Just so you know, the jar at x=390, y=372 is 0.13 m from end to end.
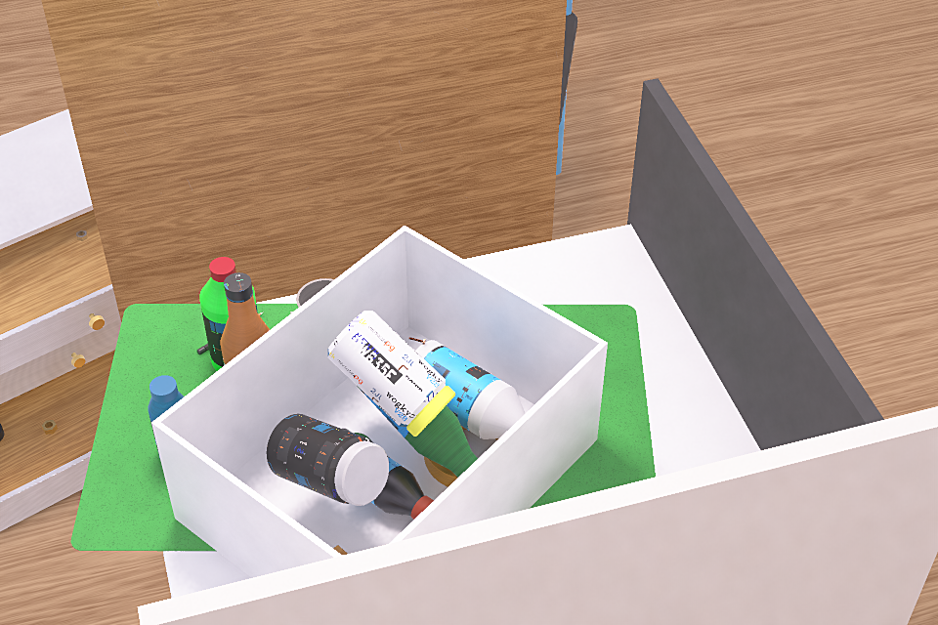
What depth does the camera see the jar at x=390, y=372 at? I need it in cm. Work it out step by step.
Actual span = 13.0 cm (as stated)
Edges: (345, 329), (436, 415)
Apparent span = √((436 − 345)² + (415 − 329)²) = 125 px
Focal length ≈ 1420 px
Distance from the camera = focal length × actual span ÷ apparent span = 1420 × 13.0 ÷ 125 = 147.7 cm
